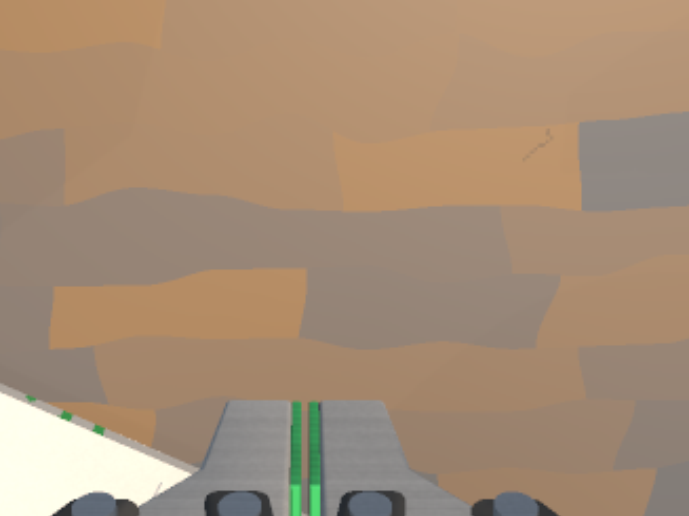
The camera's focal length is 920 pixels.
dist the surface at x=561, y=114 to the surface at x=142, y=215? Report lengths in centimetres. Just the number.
6.8

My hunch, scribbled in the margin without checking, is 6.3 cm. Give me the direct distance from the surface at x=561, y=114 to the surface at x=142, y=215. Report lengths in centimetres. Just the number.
6.8

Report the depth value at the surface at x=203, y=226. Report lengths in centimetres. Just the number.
14.6

